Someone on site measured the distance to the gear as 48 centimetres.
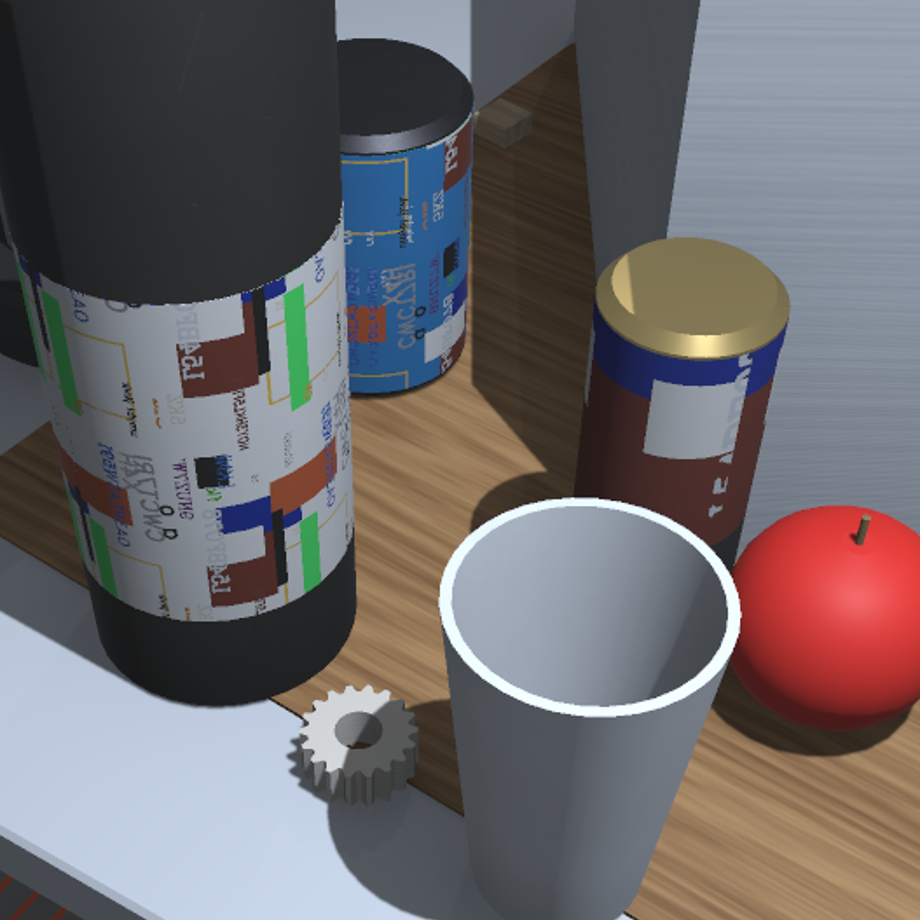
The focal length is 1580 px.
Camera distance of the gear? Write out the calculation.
Depth = 48.0 cm (your figure)
Answer: 48.0 cm
